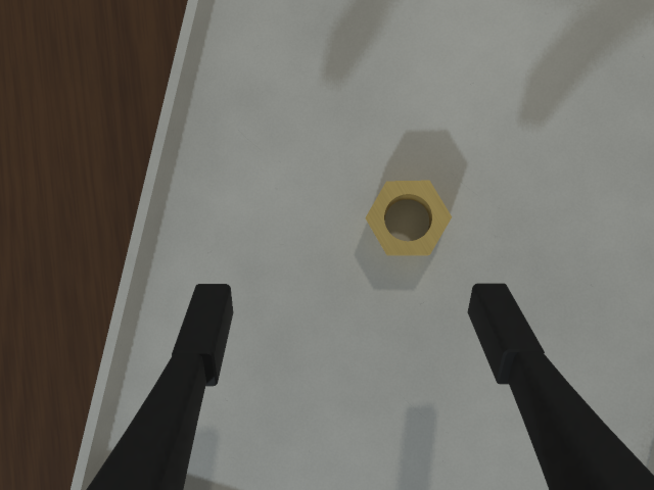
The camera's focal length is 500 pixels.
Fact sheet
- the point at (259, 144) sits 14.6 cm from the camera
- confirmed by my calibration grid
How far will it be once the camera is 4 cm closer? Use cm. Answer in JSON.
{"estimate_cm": 10.6}
